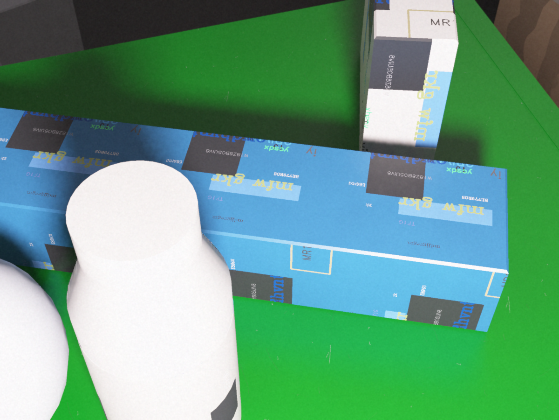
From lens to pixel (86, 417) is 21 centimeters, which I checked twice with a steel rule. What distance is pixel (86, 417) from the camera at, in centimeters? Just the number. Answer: 21
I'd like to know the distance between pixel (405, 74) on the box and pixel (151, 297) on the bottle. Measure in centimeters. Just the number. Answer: 11.5
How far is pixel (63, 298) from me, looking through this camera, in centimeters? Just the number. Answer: 23.4
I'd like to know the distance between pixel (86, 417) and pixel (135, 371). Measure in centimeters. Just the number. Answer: 5.9
